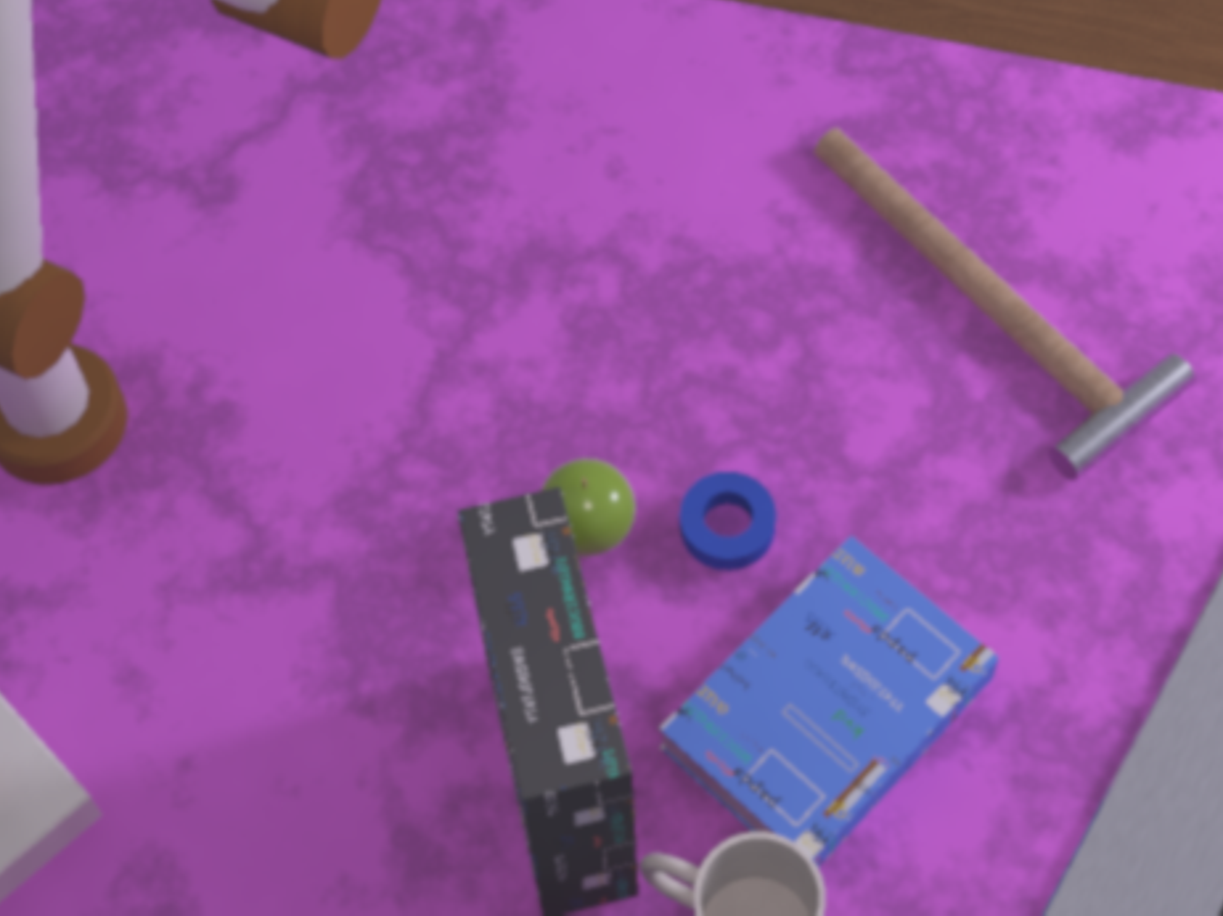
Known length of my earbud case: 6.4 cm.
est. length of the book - 17.7 cm
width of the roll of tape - 5.9 cm
